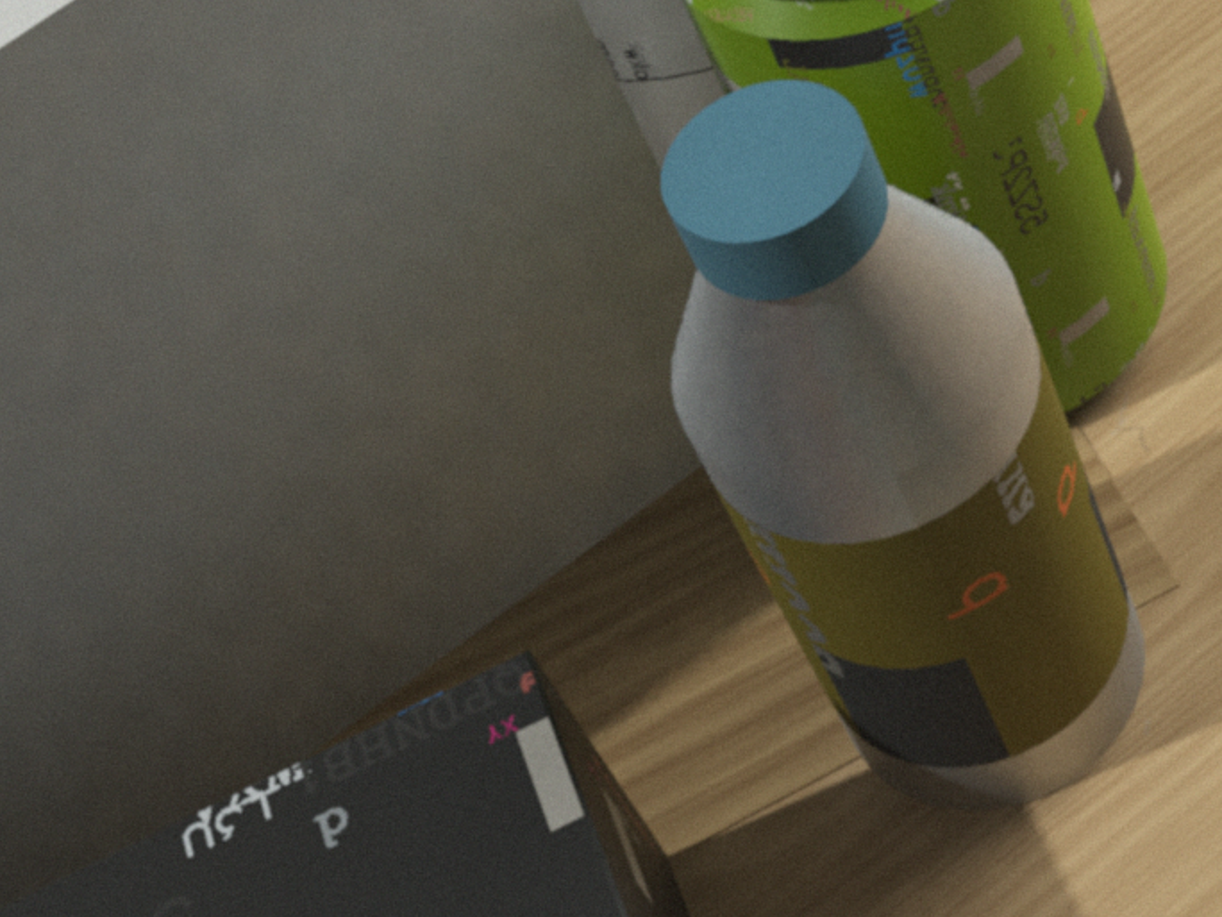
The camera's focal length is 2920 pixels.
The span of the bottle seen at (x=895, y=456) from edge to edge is 5.3 centimeters.
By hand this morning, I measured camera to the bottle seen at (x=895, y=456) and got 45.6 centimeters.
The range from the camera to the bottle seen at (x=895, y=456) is 45.6 centimeters.
